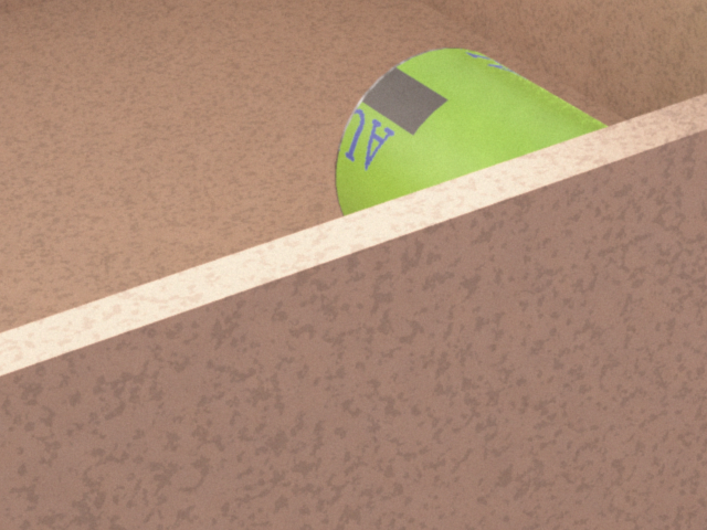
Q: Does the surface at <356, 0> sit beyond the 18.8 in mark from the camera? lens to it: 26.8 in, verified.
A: yes
